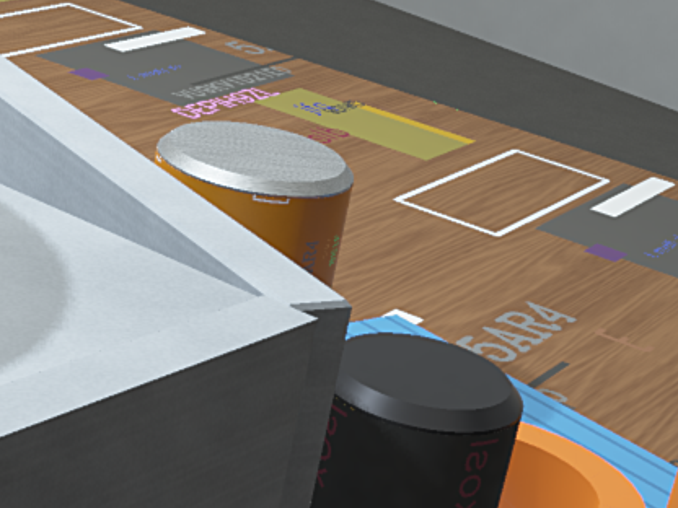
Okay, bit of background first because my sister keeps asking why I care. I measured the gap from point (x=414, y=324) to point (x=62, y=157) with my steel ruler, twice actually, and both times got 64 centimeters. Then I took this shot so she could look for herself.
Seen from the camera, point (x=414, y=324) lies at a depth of 114 centimeters.
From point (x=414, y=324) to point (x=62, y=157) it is 64 centimeters.
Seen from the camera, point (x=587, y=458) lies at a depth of 85 centimeters.
